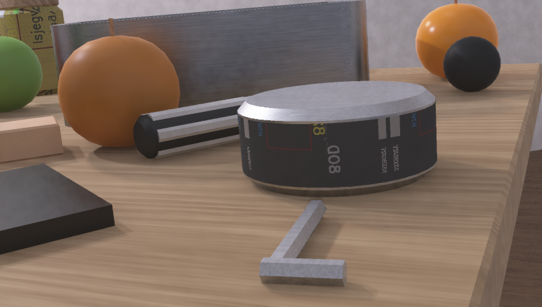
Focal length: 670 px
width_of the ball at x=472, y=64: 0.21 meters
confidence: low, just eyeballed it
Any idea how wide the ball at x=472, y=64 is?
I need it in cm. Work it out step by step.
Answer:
Distance from the camera: about 47.5 cm
Endpoints: (443, 64), (500, 64)
Span in pixels = 500 - 443 = 57 px
Physical span = distance from the camera * span in pixels / focal length = 47.5 * 57 / 670 = 4.0 cm
